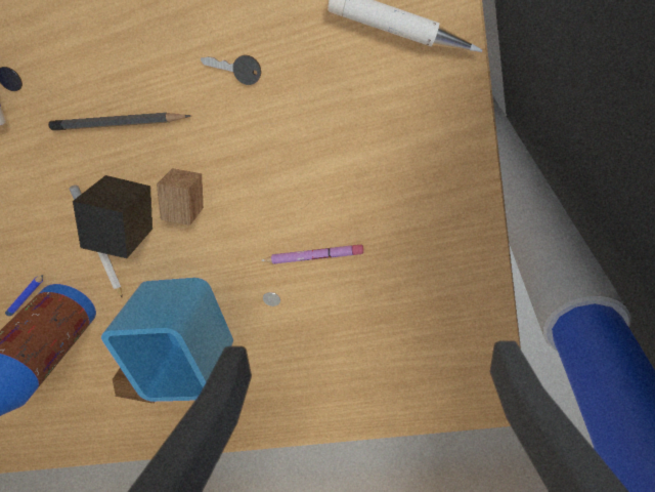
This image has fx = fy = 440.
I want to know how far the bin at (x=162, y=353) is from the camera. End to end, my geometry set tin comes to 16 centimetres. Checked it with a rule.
Measured from the camera, the bin at (x=162, y=353) is 56 centimetres away.

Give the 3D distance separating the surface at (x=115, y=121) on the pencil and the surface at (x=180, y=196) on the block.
The distance from the surface at (x=115, y=121) on the pencil to the surface at (x=180, y=196) on the block is 8.7 centimetres.

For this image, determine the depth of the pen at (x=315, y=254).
In camera coordinates, the pen at (x=315, y=254) has a depth of 46.2 centimetres.

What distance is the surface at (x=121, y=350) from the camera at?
Relative to the camera, the surface at (x=121, y=350) sits at a depth of 49 centimetres.

